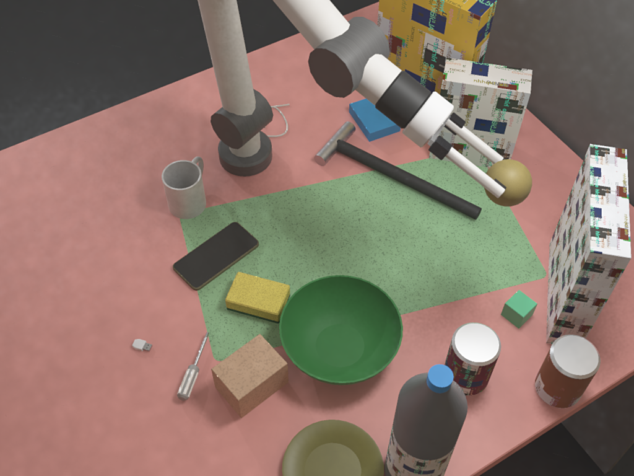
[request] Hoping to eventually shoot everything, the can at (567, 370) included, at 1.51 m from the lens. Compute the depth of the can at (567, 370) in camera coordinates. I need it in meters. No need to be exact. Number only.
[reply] 1.17
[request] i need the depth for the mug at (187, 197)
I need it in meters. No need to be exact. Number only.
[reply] 1.42
